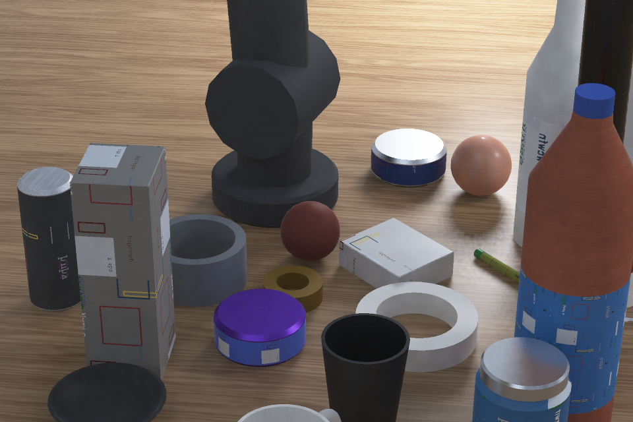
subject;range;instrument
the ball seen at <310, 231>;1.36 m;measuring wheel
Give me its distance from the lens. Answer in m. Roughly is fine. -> 1.36 m
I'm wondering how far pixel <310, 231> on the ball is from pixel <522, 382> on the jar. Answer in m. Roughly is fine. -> about 0.38 m
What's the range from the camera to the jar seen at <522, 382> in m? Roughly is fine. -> about 1.03 m
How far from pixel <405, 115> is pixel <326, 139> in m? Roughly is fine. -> about 0.11 m
